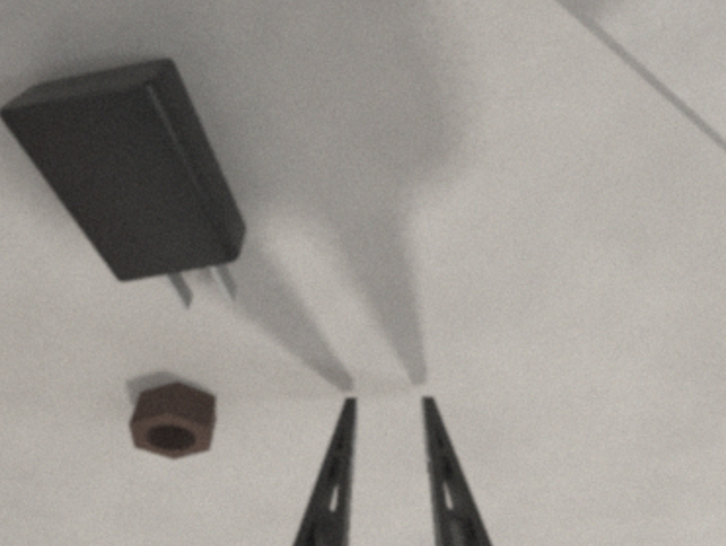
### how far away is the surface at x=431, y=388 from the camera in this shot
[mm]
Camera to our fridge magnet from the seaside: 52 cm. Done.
179 millimetres

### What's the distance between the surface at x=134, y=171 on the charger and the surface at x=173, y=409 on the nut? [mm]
91 millimetres

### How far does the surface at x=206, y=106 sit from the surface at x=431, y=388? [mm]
123 millimetres

